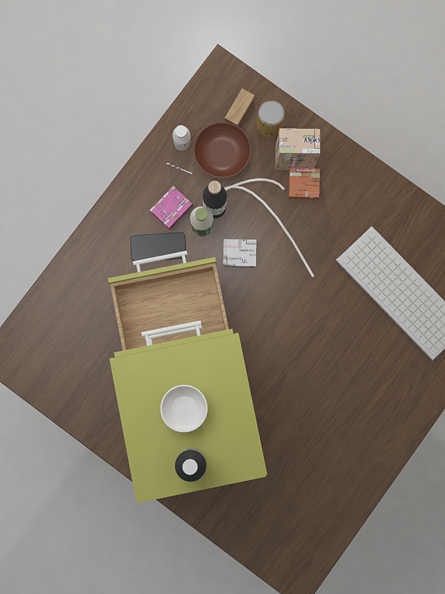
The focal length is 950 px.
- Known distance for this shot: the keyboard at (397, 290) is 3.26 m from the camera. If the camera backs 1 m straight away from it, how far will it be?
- 4.26 m.
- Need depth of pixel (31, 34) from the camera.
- Approx. 4.29 m.
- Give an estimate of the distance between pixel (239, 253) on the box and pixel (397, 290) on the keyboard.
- Approx. 0.56 m.
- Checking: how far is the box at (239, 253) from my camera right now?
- Approx. 3.26 m.
